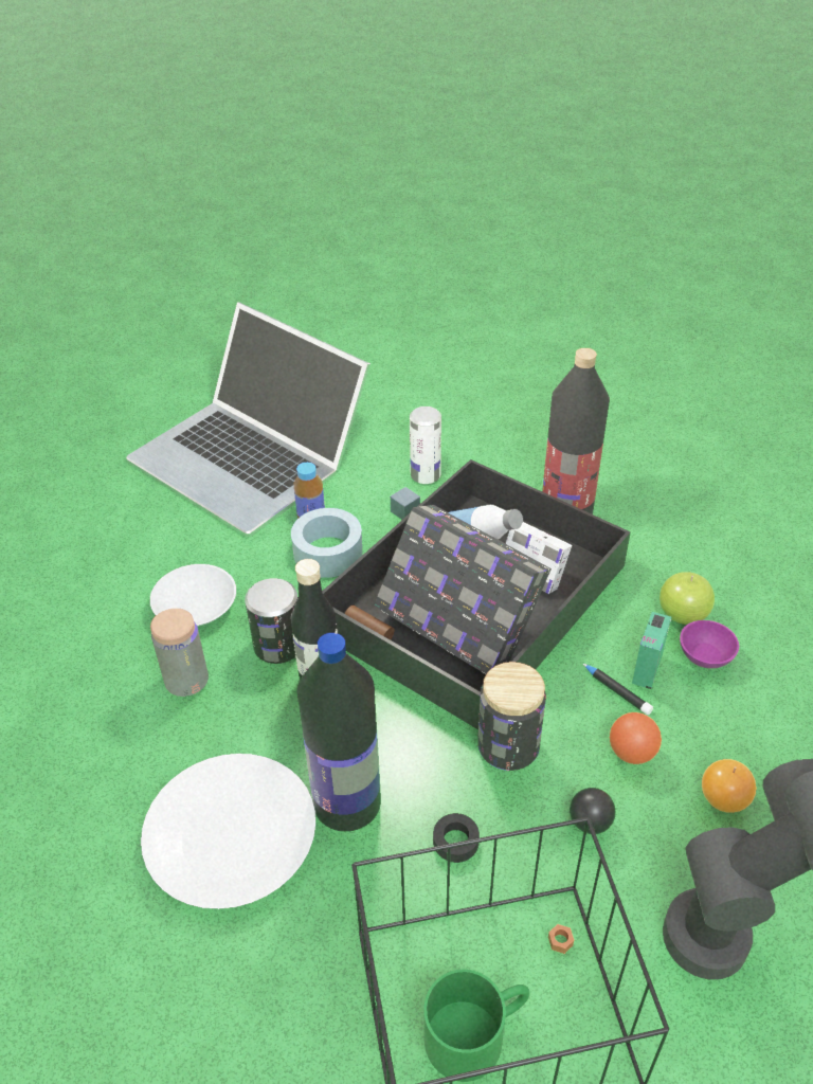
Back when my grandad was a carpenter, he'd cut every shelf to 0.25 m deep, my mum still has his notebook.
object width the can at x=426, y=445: 0.05 m
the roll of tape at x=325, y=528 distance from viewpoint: 1.67 m
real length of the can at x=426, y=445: 0.14 m
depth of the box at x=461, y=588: 1.43 m
